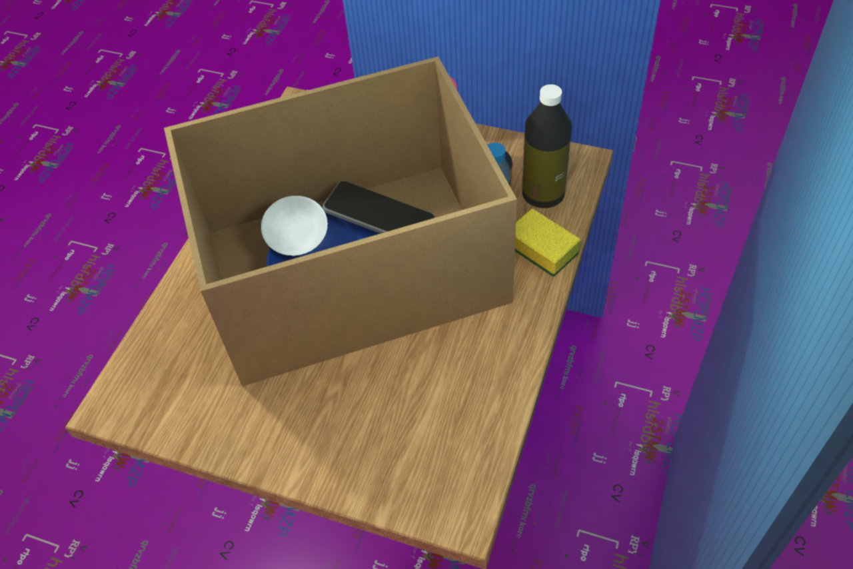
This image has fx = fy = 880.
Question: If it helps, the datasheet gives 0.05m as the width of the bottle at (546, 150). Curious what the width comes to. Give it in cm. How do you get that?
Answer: True span ≈ 5.0 cm (your figure)
So the width is 5.0 cm.
